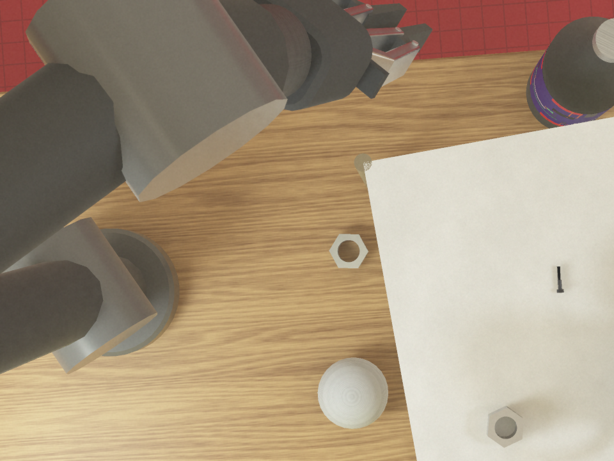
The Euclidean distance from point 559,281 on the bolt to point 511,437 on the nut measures 12.1 centimeters.
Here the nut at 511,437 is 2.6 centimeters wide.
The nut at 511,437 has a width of 2.6 centimeters.
